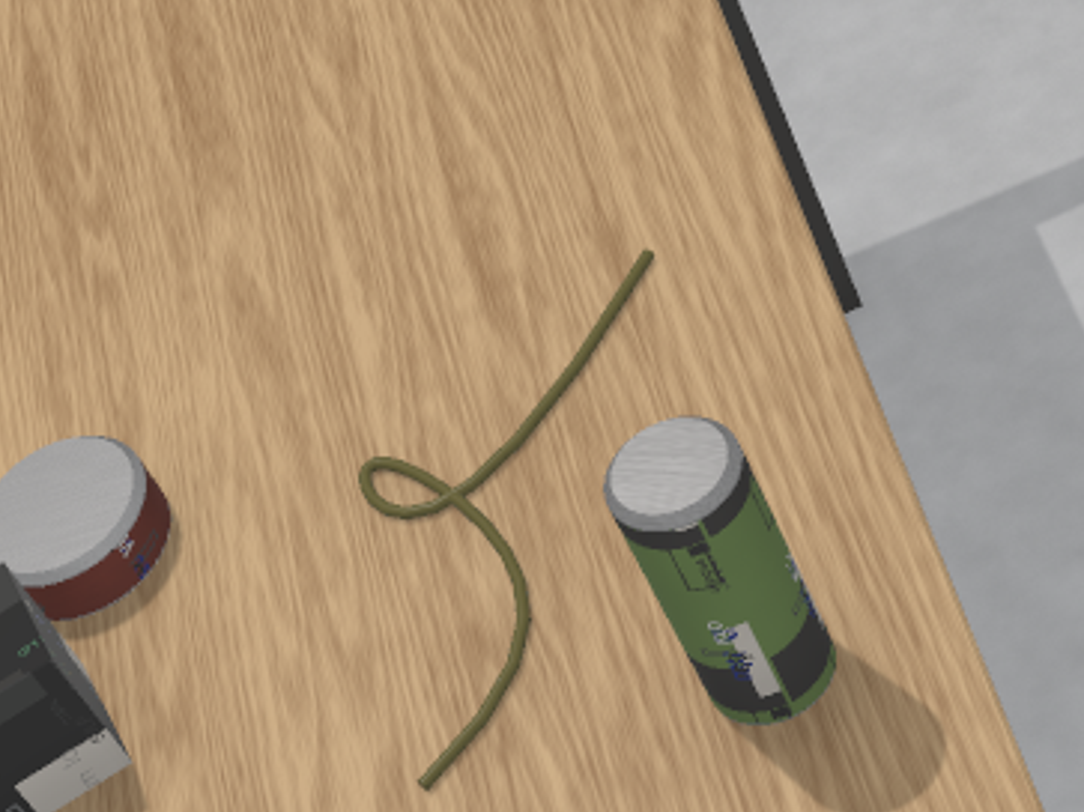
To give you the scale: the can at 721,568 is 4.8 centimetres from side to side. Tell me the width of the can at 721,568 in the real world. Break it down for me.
Real size ≈ 4.8 cm, as given
So the width is 4.8 cm.
